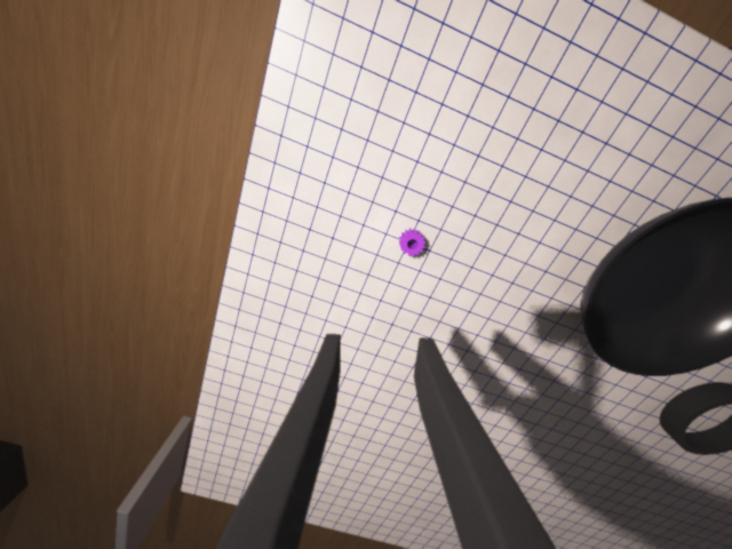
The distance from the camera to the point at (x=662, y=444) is 38 cm.
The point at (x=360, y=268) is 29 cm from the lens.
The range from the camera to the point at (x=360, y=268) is 29 cm.
